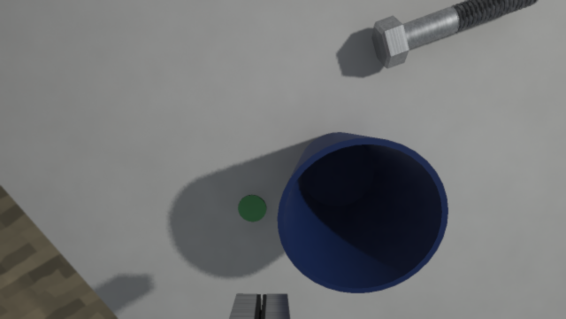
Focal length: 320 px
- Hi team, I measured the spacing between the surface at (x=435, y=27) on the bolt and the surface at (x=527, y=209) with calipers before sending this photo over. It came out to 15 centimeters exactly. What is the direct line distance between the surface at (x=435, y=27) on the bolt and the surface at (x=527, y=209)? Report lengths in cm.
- 15 centimeters.
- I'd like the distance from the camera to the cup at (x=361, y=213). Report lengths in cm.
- 20.8 centimeters.
